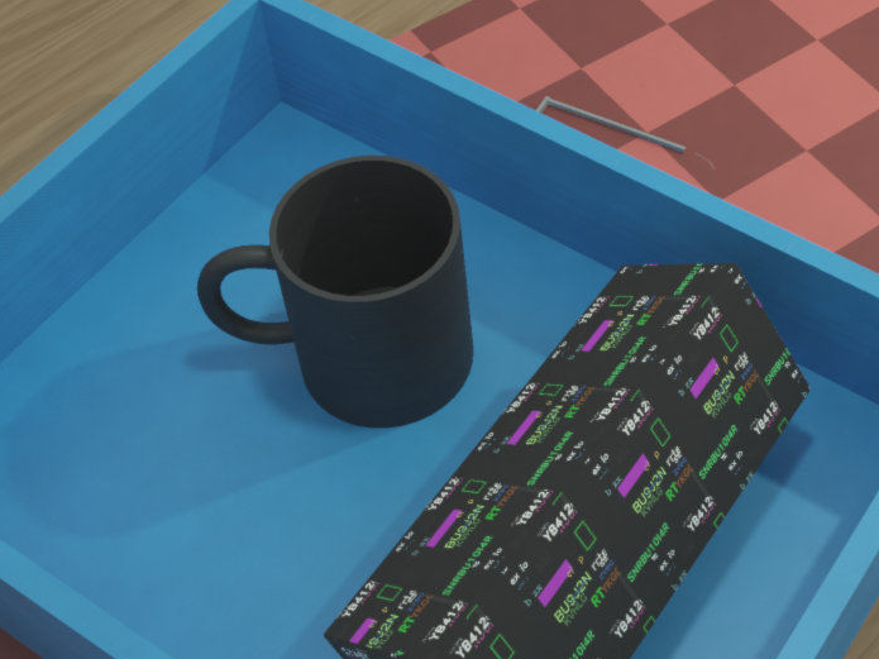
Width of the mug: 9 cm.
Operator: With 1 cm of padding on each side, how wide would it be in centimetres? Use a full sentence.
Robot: It works out to 11 cm.
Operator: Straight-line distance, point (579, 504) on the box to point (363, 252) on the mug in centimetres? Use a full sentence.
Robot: Taking depth into account, point (579, 504) on the box and point (363, 252) on the mug are 16 cm apart.
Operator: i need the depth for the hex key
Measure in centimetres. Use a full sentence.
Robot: The distance from the camera to the hex key is 65 cm.
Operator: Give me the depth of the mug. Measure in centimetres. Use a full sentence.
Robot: The z-distance from the camera to the mug is 57 cm.
